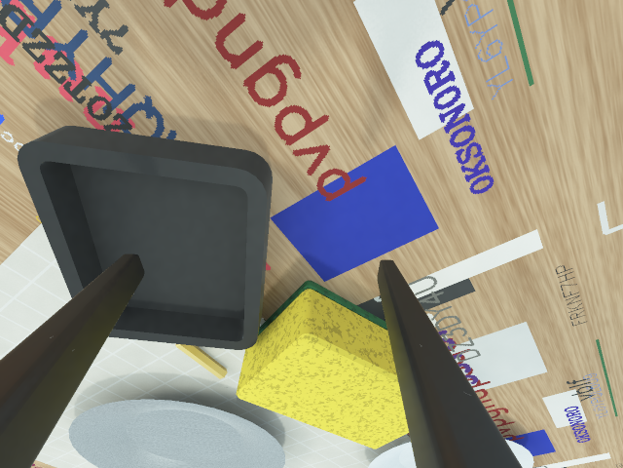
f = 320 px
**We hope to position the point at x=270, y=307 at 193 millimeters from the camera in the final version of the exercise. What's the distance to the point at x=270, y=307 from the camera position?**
Approximately 203 millimeters

